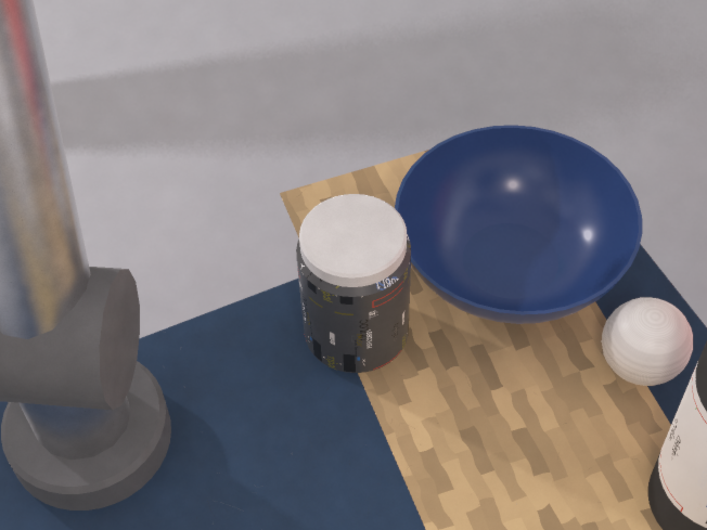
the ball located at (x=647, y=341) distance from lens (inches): 32.5
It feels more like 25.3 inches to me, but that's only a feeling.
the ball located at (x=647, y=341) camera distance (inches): 32.5
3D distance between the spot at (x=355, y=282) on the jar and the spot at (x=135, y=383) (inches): 7.5
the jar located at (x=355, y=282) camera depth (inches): 31.1
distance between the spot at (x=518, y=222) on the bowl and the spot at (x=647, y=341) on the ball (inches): 7.3
